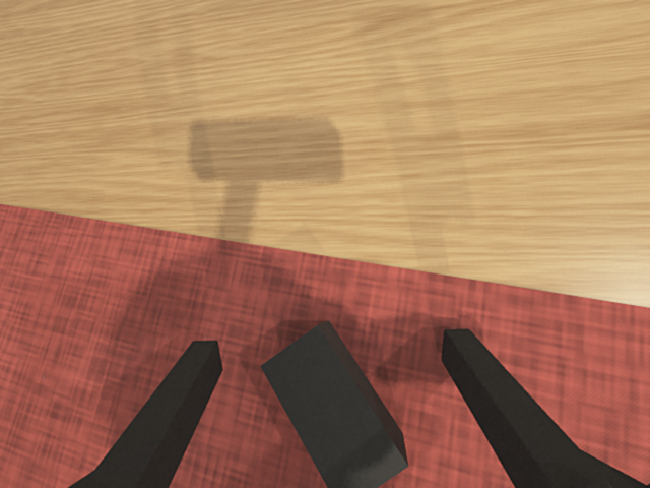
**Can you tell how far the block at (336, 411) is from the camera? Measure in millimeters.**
91 millimetres from the camera.

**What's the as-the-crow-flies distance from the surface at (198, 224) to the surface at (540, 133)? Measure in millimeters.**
About 158 millimetres.

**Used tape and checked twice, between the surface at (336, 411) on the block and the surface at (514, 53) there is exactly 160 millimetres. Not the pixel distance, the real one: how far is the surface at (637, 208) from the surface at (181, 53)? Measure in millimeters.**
I get 224 millimetres.

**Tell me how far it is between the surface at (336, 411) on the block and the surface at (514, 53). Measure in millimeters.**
Based on your figure, 160 millimetres.

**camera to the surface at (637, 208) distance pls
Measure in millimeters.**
The camera is 104 millimetres from the surface at (637, 208).

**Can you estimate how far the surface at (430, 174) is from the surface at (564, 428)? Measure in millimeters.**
It comes to 101 millimetres.

